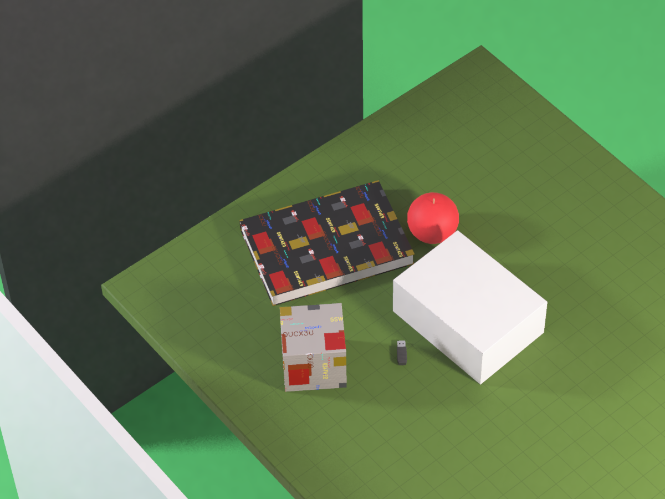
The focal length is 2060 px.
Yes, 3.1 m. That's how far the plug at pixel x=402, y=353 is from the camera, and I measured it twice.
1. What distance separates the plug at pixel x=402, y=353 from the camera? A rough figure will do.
3.1 m.
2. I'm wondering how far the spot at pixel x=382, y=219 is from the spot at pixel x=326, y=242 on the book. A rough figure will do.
About 0.1 m.
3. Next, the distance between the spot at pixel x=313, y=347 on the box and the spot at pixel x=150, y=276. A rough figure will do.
About 0.3 m.
